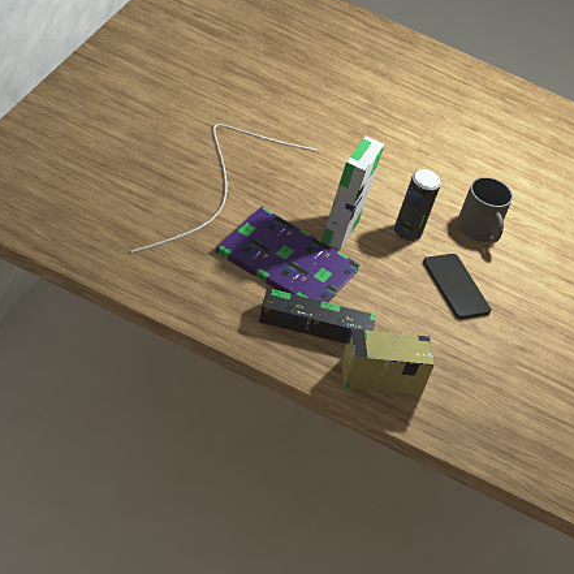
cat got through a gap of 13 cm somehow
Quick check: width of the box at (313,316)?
Roughly 5 cm.

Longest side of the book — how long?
Roughly 21 cm.

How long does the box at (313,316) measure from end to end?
Roughly 17 cm.

